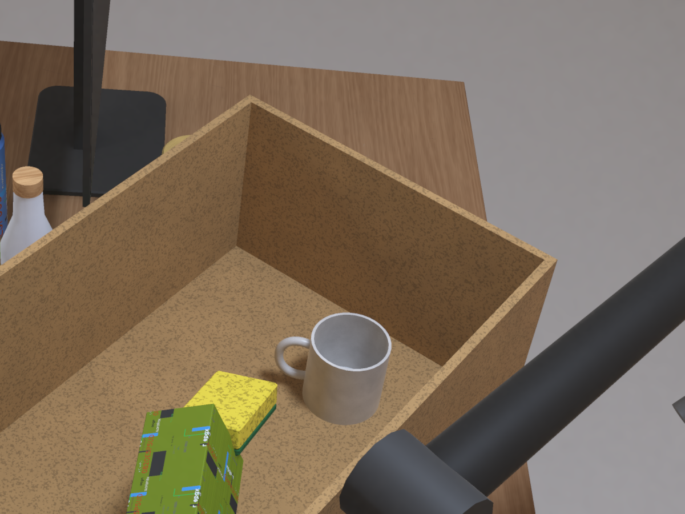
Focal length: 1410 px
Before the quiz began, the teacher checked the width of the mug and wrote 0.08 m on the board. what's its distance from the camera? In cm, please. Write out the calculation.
Physical span ≈ 8.0 cm (given)
Opposite edges: (302, 391), (391, 344)
Span in the image = sqrt((391 - 302)^2 + (391 - 344)^2) = 101 px
Distance = focal length * physical span / span in the image = 1410 * 8.0 / 101 = 111.7 cm
